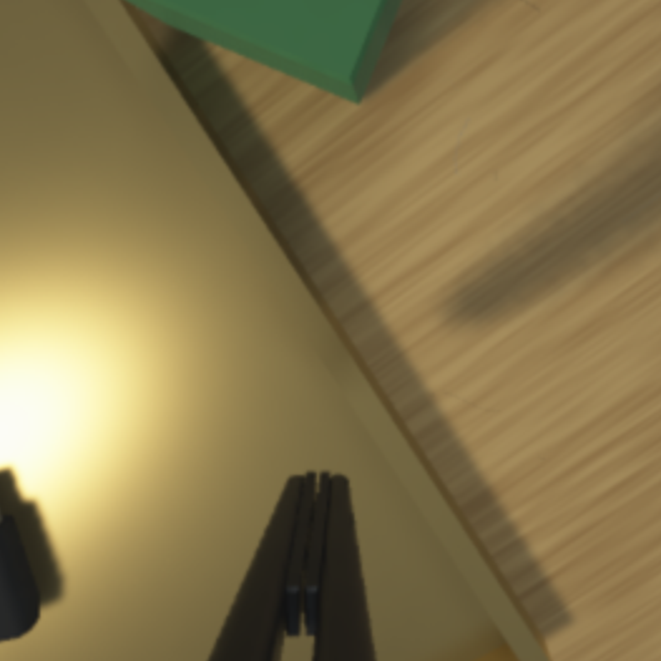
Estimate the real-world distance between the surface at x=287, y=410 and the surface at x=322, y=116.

around 3 inches

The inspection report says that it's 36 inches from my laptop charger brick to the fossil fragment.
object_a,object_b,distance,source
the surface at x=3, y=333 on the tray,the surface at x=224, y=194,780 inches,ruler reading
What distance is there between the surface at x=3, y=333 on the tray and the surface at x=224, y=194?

Roughly 3 inches. The 780 inches figure must have the wrong number or unit.

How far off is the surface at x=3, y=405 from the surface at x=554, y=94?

around 7 inches

